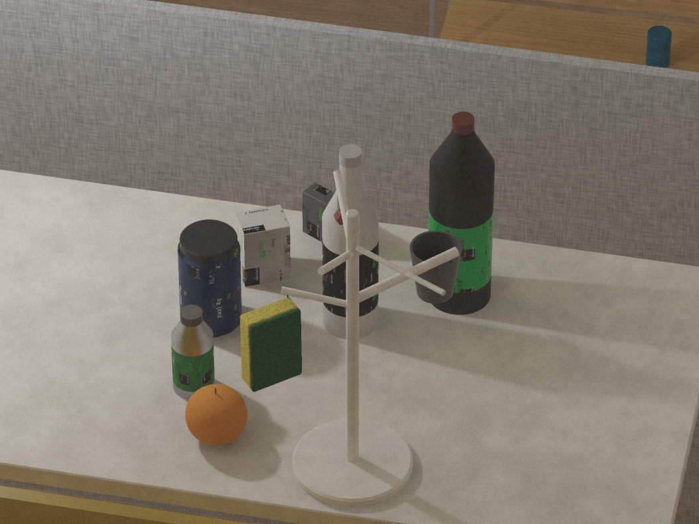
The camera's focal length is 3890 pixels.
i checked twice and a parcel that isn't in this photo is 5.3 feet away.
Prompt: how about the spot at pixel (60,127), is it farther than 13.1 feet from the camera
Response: Yes

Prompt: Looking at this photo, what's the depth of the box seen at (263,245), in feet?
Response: 17.6

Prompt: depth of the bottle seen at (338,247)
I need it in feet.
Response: 17.1

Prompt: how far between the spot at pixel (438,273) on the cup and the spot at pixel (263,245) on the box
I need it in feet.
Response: 1.4

